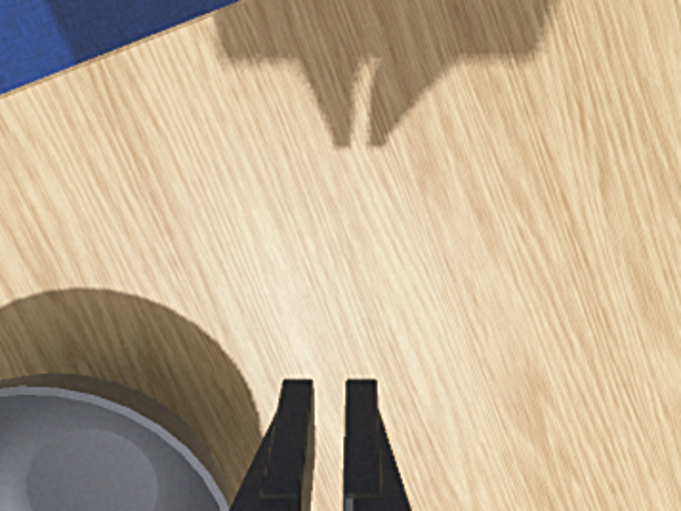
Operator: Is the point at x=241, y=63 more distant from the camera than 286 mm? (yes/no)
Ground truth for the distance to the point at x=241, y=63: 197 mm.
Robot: no
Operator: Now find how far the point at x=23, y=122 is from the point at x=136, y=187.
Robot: roughly 43 mm
